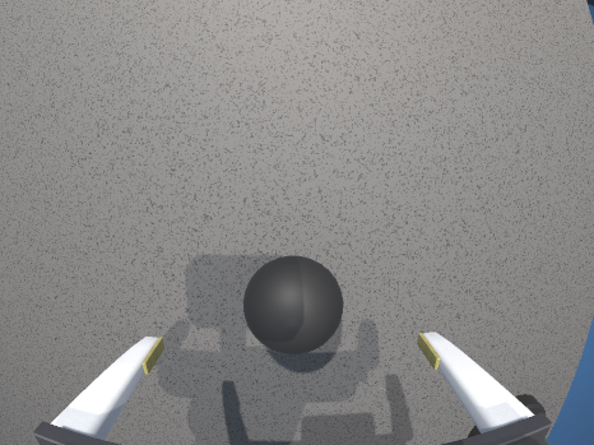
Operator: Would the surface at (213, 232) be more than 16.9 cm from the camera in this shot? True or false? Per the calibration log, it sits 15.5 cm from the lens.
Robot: false
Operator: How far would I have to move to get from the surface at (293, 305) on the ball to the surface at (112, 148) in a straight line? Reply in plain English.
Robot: The 3D distance between the surface at (293, 305) on the ball and the surface at (112, 148) comes to 12.2 cm.
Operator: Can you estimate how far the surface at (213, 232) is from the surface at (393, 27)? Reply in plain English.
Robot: As the crow flies, the surface at (393, 27) to the surface at (213, 232) is 13.8 cm.
